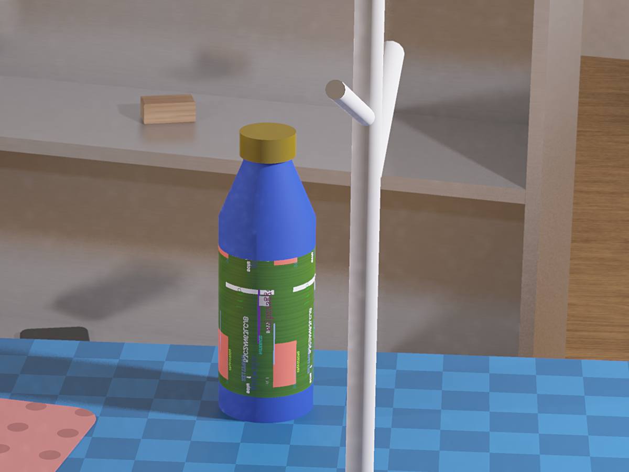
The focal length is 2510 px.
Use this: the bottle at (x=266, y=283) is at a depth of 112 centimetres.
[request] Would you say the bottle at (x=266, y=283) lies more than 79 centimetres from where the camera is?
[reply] Yes
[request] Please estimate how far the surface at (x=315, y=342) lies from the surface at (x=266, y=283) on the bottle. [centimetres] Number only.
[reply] 103
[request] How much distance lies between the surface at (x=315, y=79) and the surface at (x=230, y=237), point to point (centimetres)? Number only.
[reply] 96
